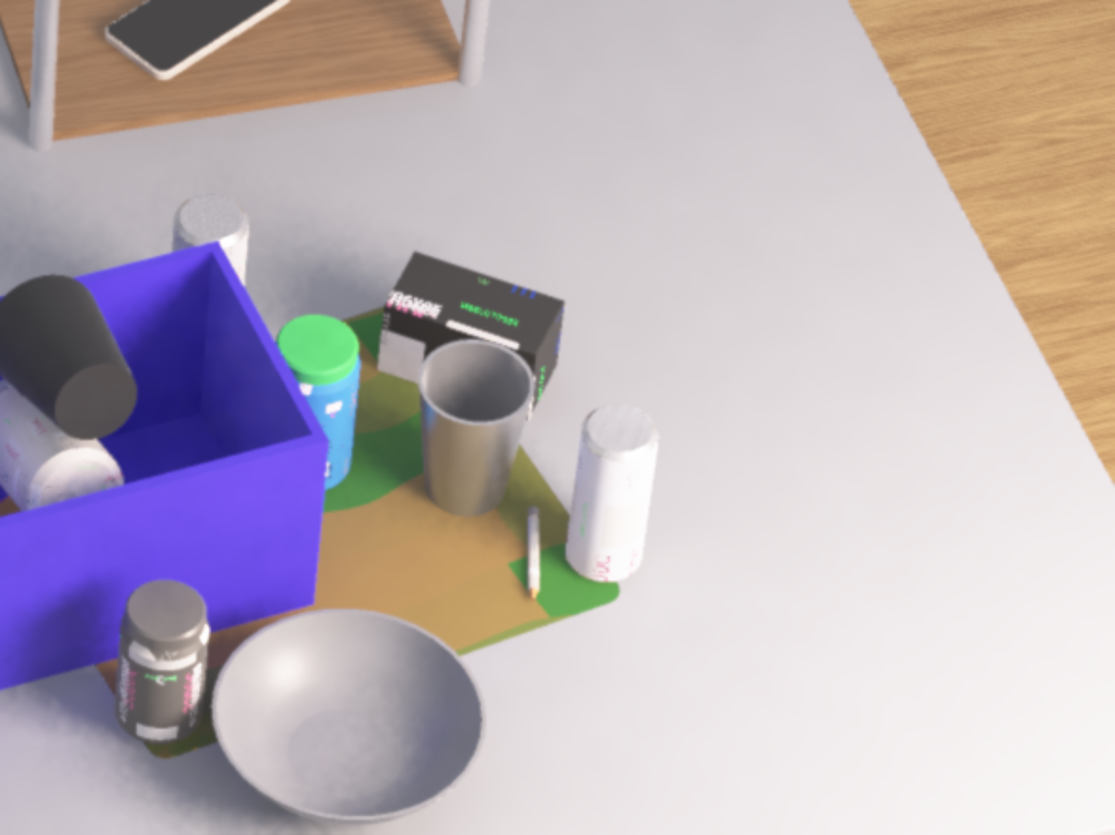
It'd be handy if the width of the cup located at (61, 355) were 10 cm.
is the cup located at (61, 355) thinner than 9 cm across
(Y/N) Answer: Y.
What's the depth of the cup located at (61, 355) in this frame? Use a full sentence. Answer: Relative to the camera, the cup located at (61, 355) sits at a depth of 476 cm.
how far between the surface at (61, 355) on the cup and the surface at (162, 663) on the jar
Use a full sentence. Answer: The segment joining the surface at (61, 355) on the cup and the surface at (162, 663) on the jar has a length of 22 cm.
